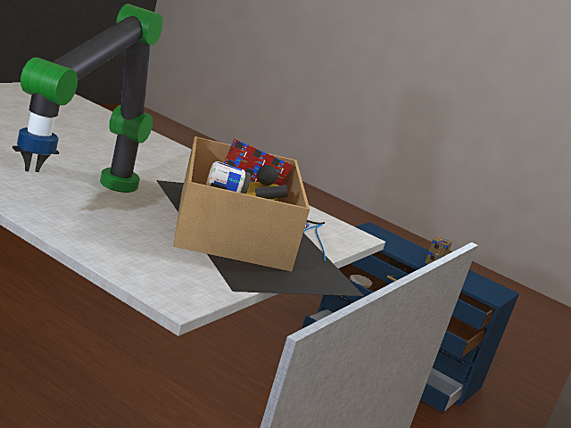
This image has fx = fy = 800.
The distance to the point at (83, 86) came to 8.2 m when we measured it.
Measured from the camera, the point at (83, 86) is 8.2 m away.
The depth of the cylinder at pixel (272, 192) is 2.67 m.
